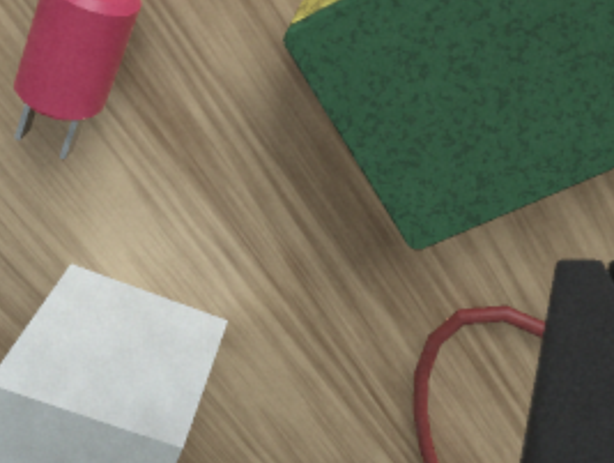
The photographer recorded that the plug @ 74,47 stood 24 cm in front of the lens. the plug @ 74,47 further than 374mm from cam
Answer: No
